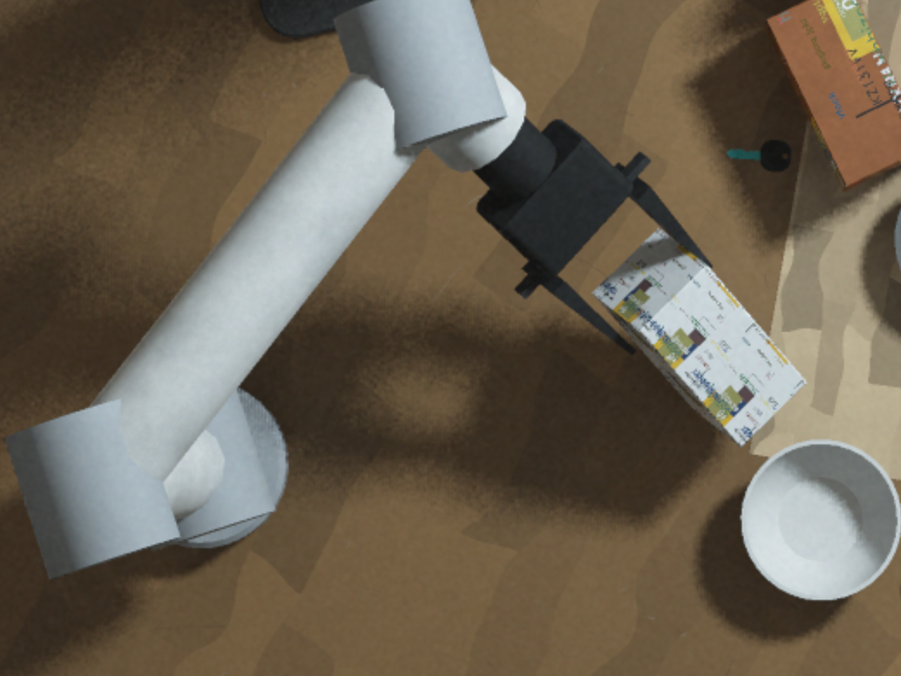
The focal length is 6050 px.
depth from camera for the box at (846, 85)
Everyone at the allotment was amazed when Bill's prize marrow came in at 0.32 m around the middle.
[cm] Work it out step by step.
Real size ≈ 6.6 cm
Opposite edges: (802, 107), (888, 65)
Size in pixels = √((888 - 802)² + (107 - 65)²) = 96 px
Distance from the camera = focal length × real size / size in pixels = 6050 × 6.6 / 96 = 415.9 cm
